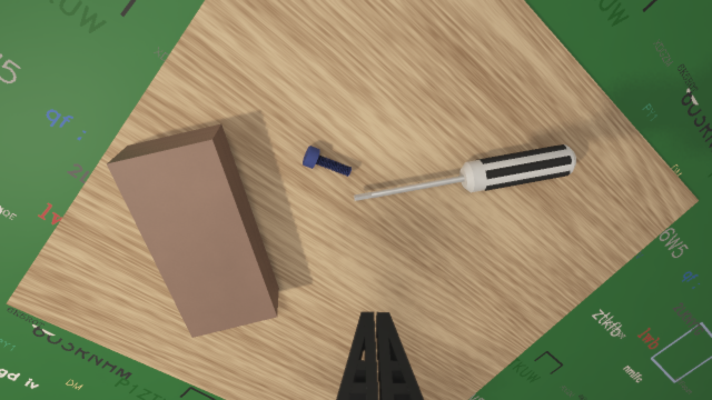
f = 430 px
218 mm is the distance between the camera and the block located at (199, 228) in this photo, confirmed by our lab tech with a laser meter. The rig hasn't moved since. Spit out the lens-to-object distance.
In camera coordinates, the block located at (199, 228) has a depth of 218 mm.
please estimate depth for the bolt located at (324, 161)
The distance between the lens and the bolt located at (324, 161) is 232 mm.
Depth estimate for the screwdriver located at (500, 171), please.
The range from the camera to the screwdriver located at (500, 171) is 236 mm.
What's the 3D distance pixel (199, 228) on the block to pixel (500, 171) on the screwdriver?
As the crow flies, pixel (199, 228) on the block to pixel (500, 171) on the screwdriver is 161 mm.
